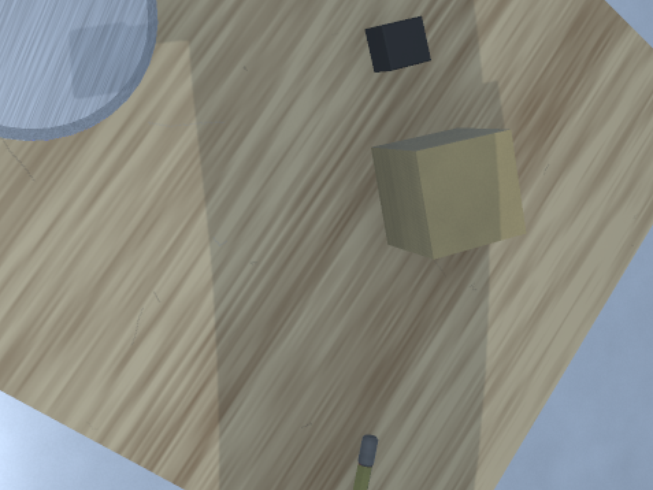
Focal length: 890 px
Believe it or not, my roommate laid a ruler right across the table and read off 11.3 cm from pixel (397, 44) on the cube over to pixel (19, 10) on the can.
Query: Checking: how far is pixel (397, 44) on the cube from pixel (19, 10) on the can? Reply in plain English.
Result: I get 11.3 cm.
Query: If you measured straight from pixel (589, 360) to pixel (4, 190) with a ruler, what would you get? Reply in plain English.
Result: I get 21.8 cm.
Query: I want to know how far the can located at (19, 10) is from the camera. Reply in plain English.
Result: It's 22.6 cm away.
